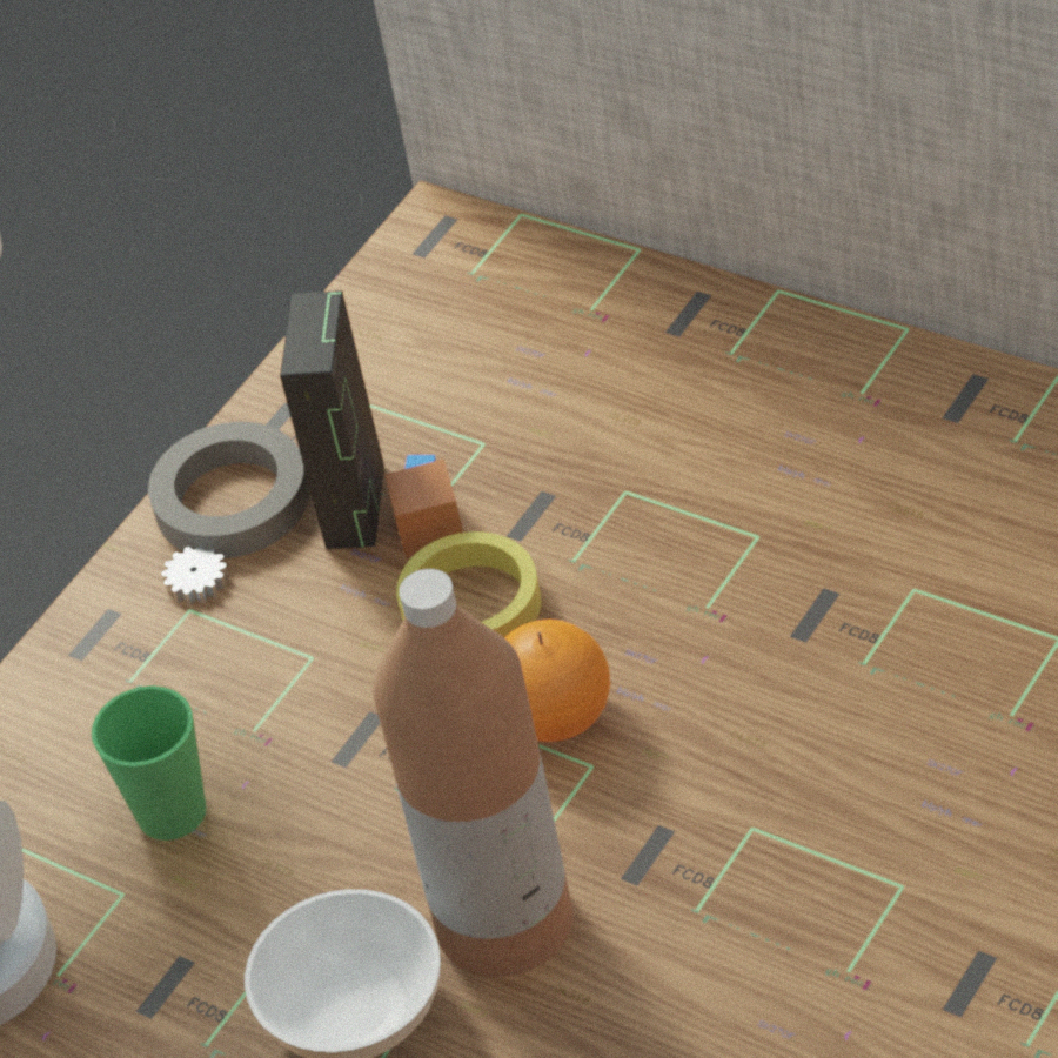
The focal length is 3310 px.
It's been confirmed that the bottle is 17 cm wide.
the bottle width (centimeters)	17
